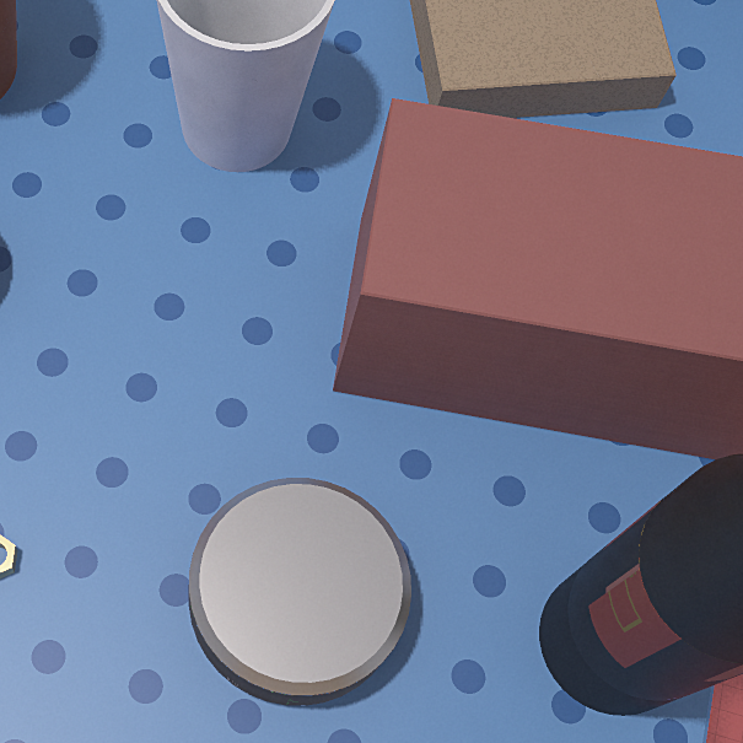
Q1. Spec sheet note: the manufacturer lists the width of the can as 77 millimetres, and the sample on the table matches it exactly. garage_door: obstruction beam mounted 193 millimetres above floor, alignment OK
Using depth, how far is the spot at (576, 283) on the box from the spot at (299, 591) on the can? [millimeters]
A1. It comes to 141 millimetres.

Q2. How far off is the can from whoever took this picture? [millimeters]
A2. 420 millimetres from the camera.

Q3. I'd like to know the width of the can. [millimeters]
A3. It's 77 millimetres.

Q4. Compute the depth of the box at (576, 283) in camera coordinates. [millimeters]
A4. 406 millimetres.

